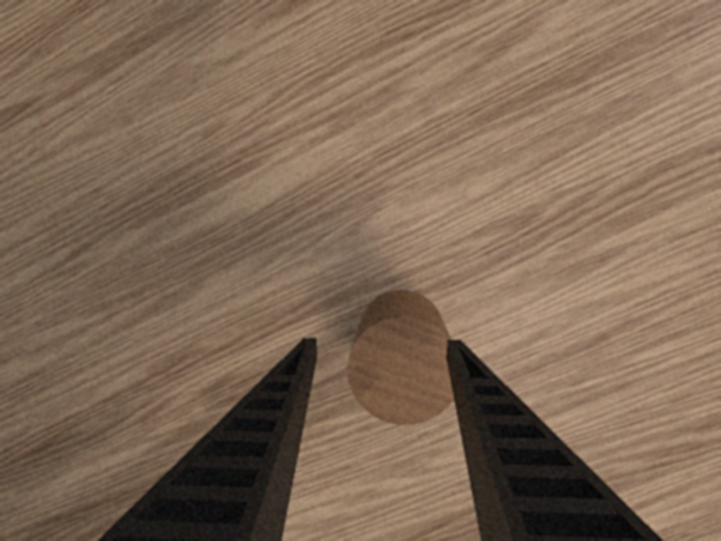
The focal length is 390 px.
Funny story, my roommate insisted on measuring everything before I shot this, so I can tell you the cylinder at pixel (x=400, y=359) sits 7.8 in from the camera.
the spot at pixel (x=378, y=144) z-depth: 9.8 in.
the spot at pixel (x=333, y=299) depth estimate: 10.5 in.
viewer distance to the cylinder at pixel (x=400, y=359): 7.8 in.
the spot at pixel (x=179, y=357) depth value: 11.2 in.
